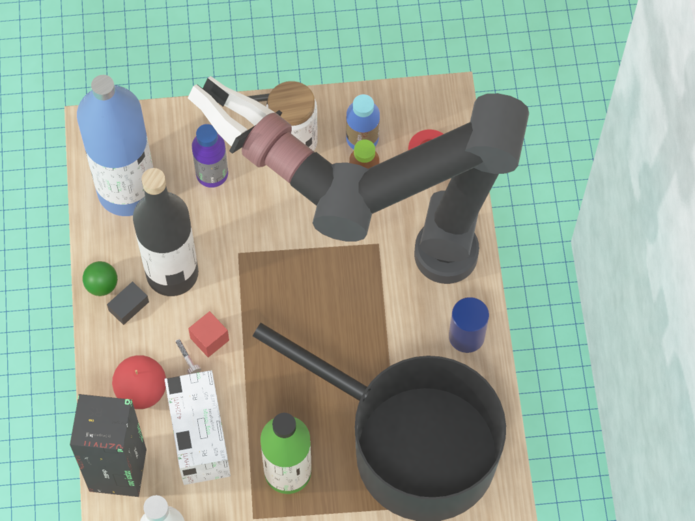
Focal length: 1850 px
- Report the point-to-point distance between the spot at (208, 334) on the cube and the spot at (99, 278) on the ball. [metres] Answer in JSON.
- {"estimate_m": 0.18}
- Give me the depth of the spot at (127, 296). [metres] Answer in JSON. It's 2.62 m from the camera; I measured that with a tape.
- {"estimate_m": 2.62}
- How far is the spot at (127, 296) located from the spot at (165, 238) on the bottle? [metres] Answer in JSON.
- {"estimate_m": 0.18}
